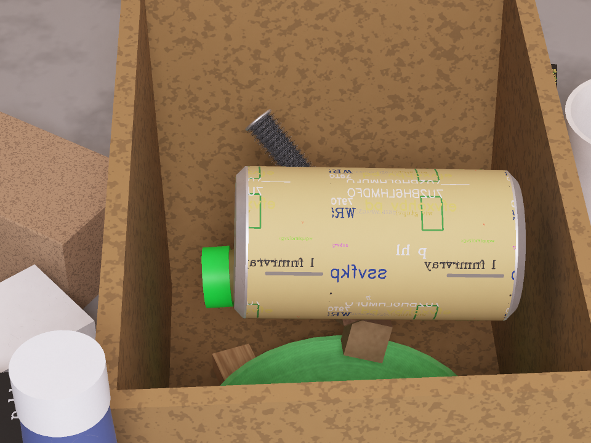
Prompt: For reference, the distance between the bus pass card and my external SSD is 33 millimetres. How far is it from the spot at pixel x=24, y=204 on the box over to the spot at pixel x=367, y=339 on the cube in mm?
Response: 222 millimetres.

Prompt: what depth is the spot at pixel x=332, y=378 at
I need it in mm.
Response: 898 millimetres.

